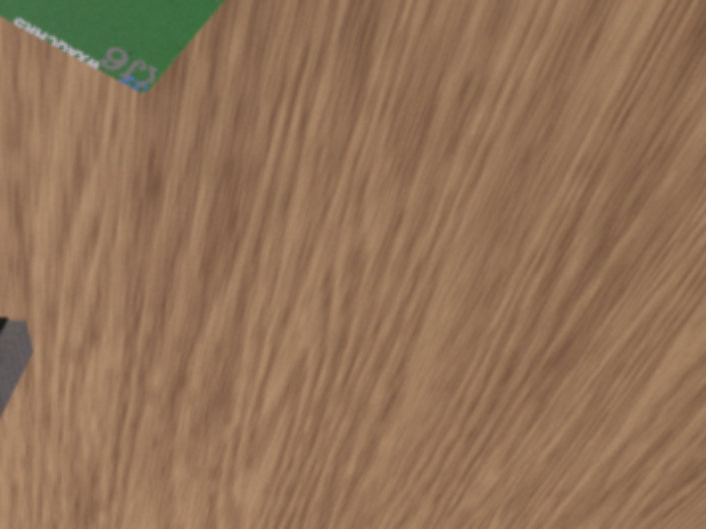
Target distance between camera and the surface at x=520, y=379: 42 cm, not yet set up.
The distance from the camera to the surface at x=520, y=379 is 31 cm.
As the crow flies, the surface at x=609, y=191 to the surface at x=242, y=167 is 9 cm.
